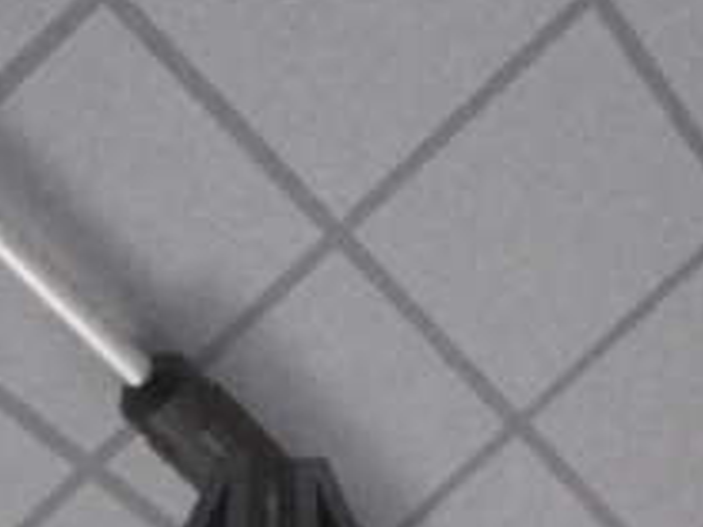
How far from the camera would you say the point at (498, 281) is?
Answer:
approx. 196 mm
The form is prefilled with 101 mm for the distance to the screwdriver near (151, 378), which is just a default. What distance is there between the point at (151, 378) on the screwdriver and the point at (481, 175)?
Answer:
approx. 58 mm
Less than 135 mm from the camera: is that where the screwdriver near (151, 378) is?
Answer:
no
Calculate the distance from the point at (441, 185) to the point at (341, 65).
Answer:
approx. 25 mm
